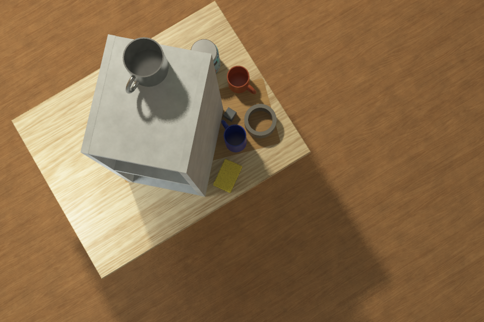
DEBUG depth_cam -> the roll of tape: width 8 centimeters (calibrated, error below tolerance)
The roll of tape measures 8 centimeters across.
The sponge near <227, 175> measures 5 centimeters across.
